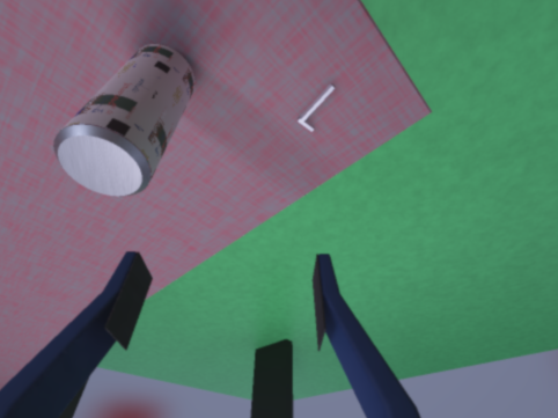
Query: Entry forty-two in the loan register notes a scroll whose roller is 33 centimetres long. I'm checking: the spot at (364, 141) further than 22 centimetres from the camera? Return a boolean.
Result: true
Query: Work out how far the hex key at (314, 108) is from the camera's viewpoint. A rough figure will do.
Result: I'd estimate 28 centimetres.
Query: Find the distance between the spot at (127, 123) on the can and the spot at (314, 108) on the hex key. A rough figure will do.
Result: Roughly 17 centimetres.
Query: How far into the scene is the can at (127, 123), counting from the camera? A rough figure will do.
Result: Close to 17 centimetres.
